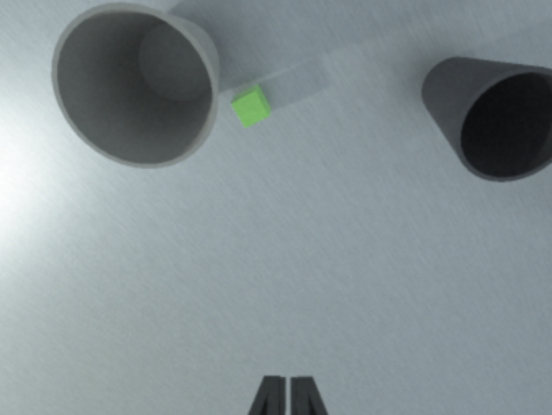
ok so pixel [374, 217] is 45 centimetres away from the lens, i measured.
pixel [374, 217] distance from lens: 45 centimetres.
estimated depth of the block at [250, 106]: 36 centimetres.
